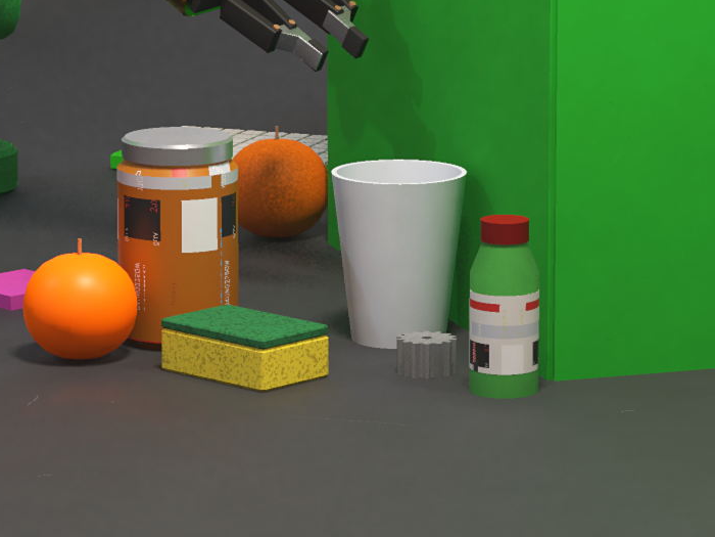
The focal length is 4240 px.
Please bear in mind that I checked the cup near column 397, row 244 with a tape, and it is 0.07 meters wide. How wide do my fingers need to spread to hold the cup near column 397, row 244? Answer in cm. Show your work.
True size ≈ 7.0 cm (given)
There's nothing to calculate: the width is 7.0 cm.
